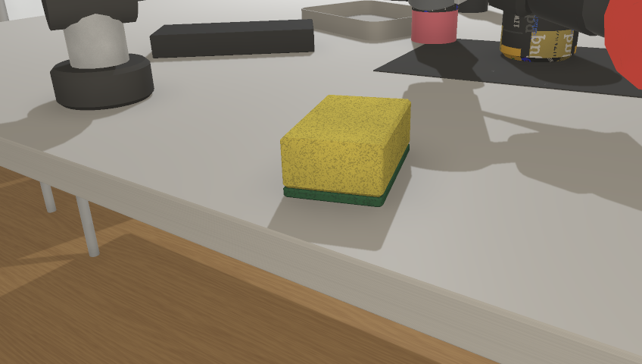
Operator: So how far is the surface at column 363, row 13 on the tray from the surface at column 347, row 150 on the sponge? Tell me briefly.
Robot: 72.9 centimetres or so.
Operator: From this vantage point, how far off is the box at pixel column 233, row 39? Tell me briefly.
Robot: About 72.4 centimetres from the camera.
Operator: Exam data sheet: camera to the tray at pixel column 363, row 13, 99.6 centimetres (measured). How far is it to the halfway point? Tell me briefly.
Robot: Going by the figure you gave, it's 49.8 centimetres.
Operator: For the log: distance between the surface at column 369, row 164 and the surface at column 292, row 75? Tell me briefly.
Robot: I get 32.7 centimetres.
